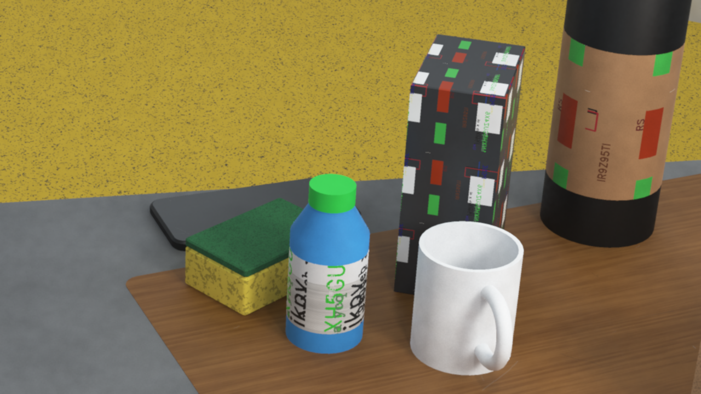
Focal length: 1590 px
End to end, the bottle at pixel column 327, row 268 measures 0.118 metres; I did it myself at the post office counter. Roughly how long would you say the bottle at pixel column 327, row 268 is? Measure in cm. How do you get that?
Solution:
Real size ≈ 11.8 cm, as given
No estimate is needed, so the answer is 11.8 cm.
